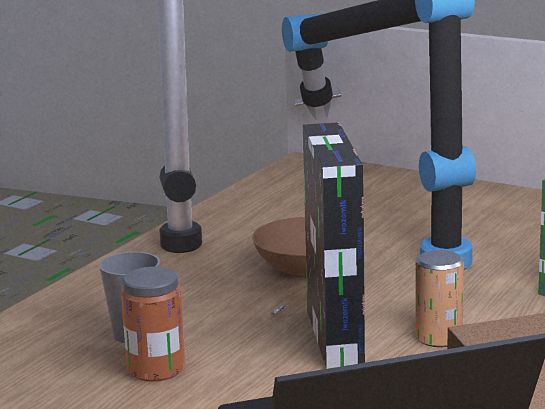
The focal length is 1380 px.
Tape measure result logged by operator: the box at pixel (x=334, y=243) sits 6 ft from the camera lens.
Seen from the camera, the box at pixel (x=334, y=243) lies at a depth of 6 ft.
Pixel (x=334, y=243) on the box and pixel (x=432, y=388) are 1 ft apart.
